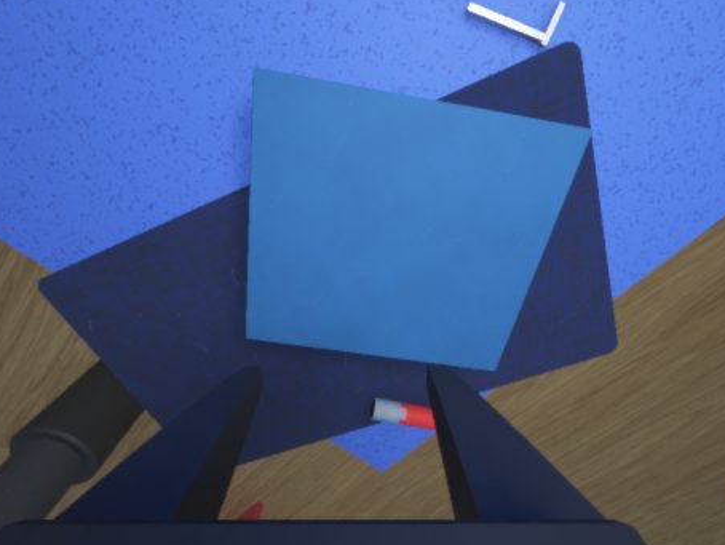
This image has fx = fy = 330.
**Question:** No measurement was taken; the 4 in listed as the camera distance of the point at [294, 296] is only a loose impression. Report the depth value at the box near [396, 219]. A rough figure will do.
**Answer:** 9 in.

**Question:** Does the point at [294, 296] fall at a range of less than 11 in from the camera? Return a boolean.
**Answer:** True

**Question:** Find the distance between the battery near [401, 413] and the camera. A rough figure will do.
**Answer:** 13 in.

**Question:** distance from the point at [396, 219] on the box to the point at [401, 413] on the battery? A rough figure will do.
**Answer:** 8 in.

